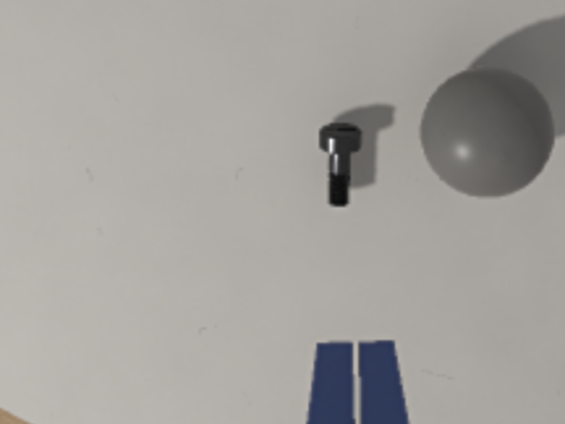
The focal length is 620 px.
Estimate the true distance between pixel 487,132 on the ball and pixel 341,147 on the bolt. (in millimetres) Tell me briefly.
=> Straight line: 53 mm.
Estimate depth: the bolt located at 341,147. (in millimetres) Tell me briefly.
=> About 210 mm.
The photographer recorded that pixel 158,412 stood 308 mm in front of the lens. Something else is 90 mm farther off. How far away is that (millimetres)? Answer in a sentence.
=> It works out to 398 mm.
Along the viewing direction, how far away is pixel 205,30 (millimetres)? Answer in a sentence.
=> The camera is 221 mm from pixel 205,30.
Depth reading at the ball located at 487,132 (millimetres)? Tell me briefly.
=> 184 mm.
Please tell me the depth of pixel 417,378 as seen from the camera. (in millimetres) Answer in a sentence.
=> The depth is 286 mm.
